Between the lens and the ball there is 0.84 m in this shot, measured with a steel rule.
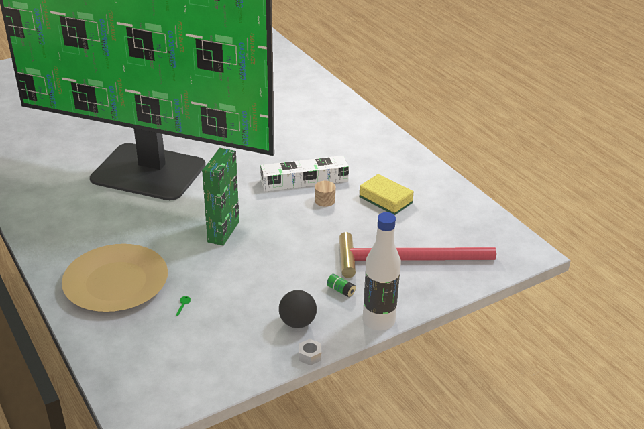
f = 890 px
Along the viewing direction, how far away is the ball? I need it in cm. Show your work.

Depth ≈ 84.0 cm (from the question)
Answer: 84.0 cm
